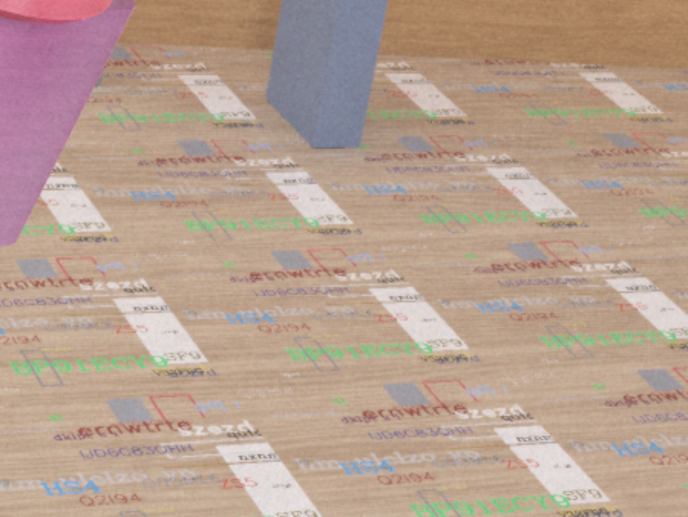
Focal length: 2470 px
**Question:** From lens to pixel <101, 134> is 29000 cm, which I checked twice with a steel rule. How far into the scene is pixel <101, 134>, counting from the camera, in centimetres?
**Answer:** Roughly 358.5 cm. The 29000 cm figure must have the wrong number or unit.

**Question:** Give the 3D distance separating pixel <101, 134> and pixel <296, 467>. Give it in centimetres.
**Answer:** Around 91.9 cm.

